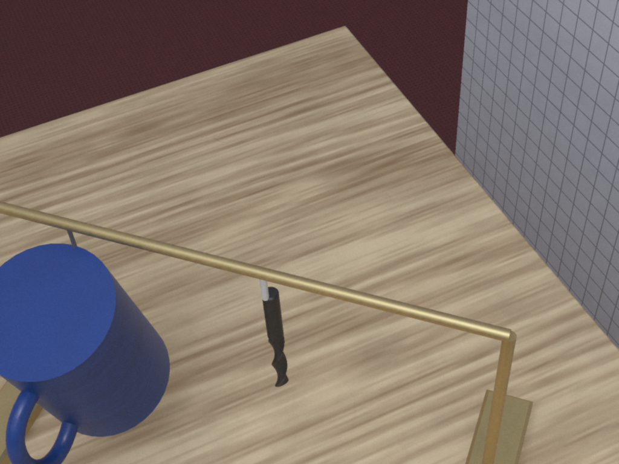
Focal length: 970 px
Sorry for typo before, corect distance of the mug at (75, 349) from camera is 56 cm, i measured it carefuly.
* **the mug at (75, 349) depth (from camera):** 56 cm.
